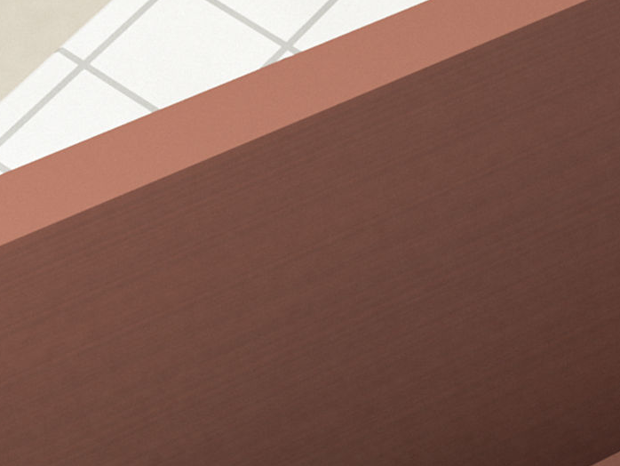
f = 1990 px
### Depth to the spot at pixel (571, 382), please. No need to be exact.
50 centimetres

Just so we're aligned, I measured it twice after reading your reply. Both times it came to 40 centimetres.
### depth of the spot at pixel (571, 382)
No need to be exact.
40 centimetres

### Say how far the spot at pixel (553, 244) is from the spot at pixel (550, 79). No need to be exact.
5 centimetres

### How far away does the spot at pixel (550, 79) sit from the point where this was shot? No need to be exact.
30 centimetres

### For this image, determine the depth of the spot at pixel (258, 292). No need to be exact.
31 centimetres

